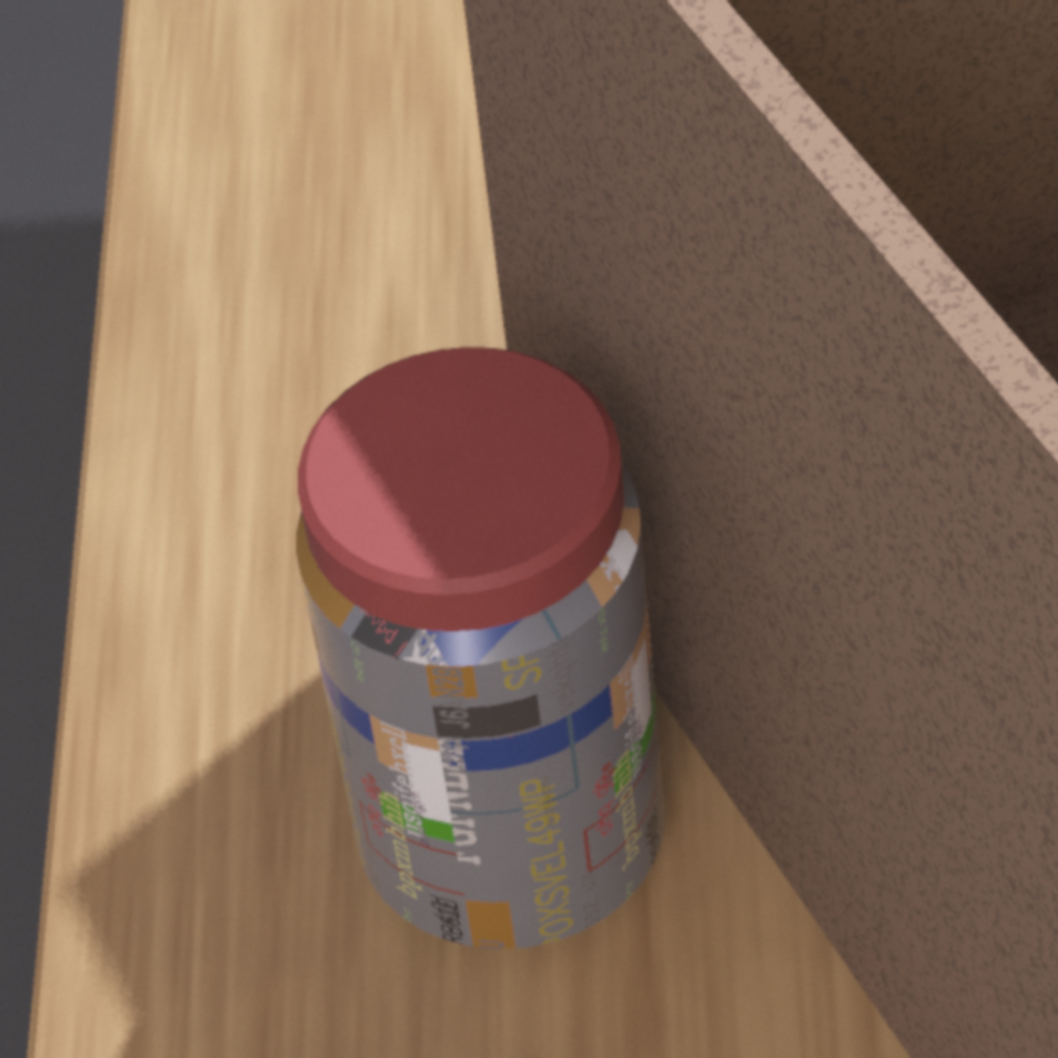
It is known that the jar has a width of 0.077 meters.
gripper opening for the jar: 0.077 meters
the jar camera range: 0.769 meters
